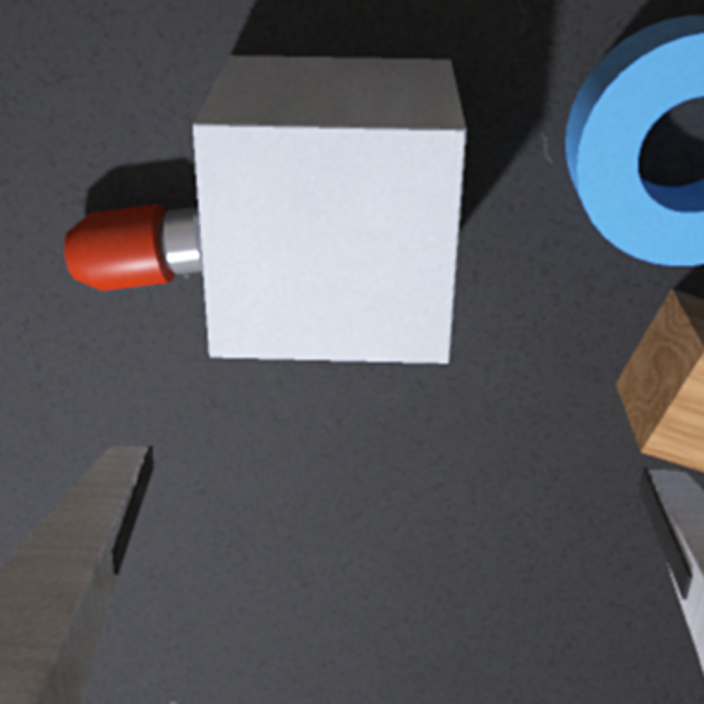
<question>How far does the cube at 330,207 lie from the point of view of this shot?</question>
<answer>22.4 cm</answer>
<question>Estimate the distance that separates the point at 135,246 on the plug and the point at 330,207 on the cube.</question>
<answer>7.3 cm</answer>
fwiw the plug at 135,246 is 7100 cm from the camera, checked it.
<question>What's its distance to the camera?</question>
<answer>Roughly 27.2 cm. The 7100 cm figure must have the wrong number or unit.</answer>
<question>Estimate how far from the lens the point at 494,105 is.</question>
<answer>27.1 cm</answer>
